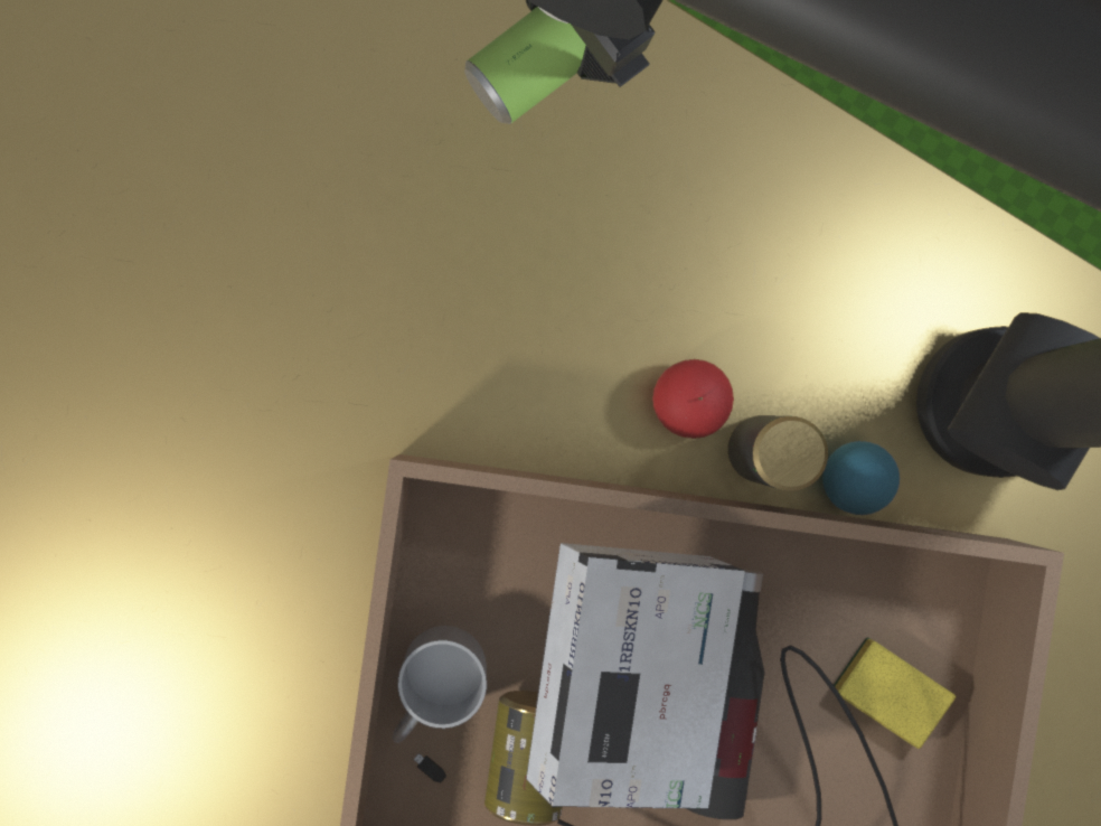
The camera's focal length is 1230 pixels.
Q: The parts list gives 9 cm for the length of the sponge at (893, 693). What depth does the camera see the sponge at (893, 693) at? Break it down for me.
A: True span = 9.0 cm (from the question)
Edges: (848, 662), (937, 722)
Apparent span = √((937 - 848)² + (722 - 662)²) = 107 px
Distance from the camera = focal length × true span / apparent span = 1230 × 9.0 / 107 = 103.5 cm
